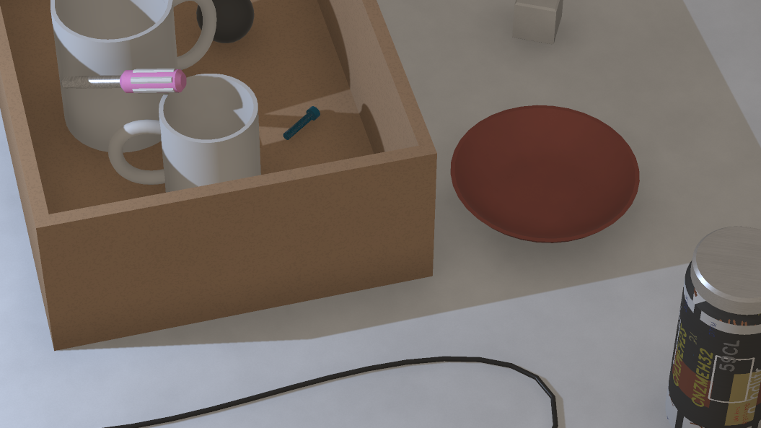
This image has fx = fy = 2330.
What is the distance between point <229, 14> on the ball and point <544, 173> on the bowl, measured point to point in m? 0.26 meters or so.
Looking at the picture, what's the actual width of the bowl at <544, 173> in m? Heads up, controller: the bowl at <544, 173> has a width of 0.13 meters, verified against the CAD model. The stated value is 0.13 meters.
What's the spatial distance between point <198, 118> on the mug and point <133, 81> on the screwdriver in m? 0.06 meters
